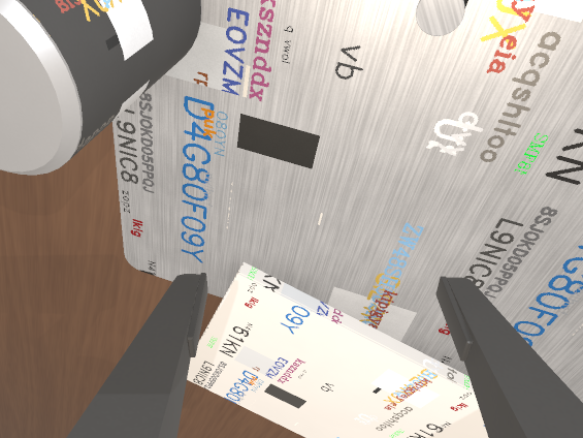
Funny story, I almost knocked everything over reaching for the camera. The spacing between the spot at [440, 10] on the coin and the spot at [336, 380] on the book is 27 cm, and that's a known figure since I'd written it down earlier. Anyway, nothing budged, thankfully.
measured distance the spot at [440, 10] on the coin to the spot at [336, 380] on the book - 27 cm
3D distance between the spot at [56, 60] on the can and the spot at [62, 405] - 55 cm
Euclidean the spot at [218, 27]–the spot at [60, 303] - 31 cm
